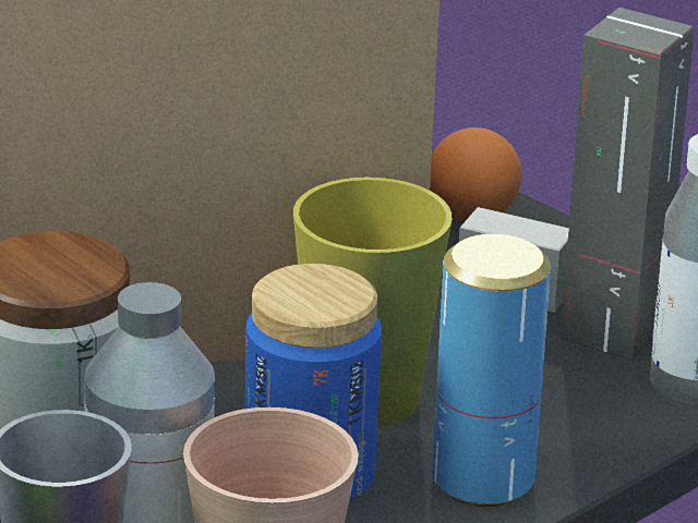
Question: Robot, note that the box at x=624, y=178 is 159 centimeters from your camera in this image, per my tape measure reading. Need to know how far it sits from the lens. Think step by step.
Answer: Distance from the camera ~ 159.0 cm (from the question)
So the depth is 159.0 cm.
